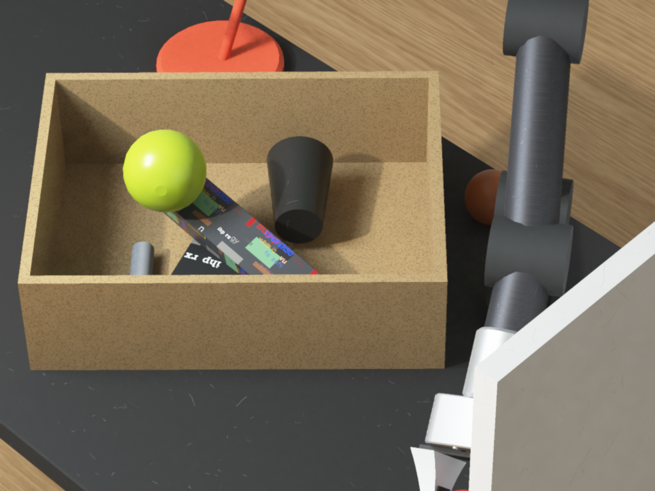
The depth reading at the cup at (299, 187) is 7.9 ft.
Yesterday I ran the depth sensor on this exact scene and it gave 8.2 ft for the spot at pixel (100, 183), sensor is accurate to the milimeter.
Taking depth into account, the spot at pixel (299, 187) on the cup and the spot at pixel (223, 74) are 0.5 ft apart.
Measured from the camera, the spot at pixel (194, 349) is 7.5 ft away.
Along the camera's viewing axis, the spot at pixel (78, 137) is 8.2 ft out.
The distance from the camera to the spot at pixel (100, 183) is 8.2 ft.
